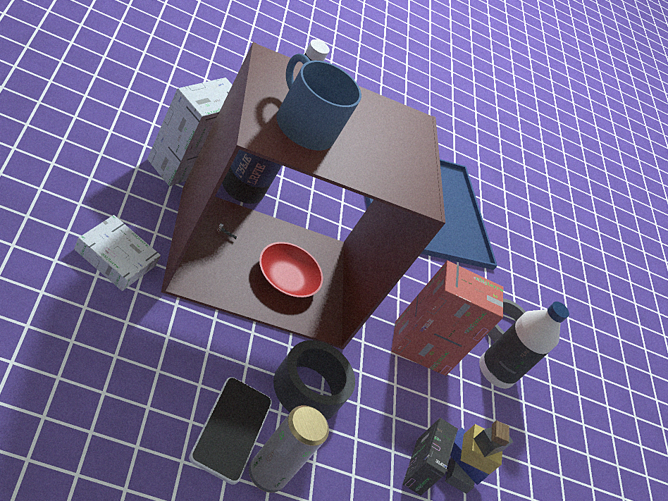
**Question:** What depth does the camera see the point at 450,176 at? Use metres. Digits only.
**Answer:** 1.744

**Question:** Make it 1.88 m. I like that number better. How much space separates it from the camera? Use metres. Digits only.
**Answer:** 1.744

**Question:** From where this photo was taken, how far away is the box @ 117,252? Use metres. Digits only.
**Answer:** 1.22

